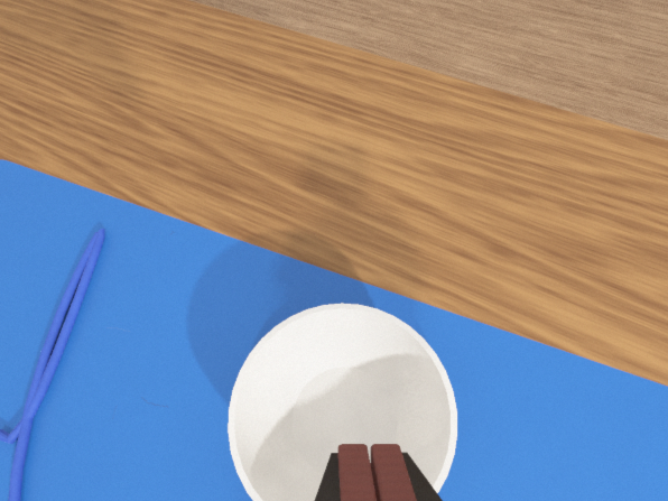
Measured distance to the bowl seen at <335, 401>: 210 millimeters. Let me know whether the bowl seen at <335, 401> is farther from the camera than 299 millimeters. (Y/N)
N

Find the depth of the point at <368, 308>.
199 millimeters

